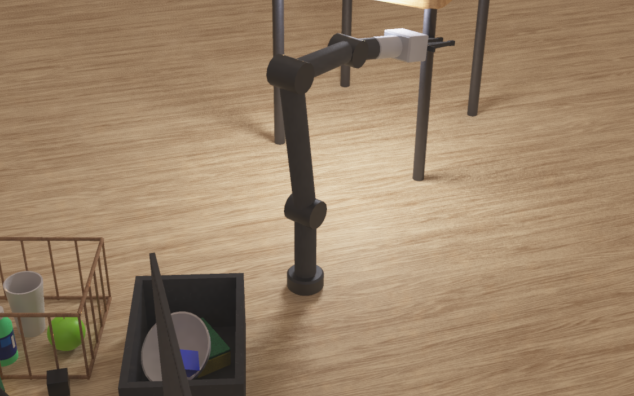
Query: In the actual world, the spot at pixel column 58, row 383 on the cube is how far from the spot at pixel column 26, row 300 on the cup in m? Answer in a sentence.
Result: The vector from the spot at pixel column 58, row 383 on the cube to the spot at pixel column 26, row 300 on the cup has a length of 0.2 m.
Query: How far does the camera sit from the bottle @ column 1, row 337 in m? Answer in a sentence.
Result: Seen from the camera, the bottle @ column 1, row 337 lies at a depth of 1.7 m.
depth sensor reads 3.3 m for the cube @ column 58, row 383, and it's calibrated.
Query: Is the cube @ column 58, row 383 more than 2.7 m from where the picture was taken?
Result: yep
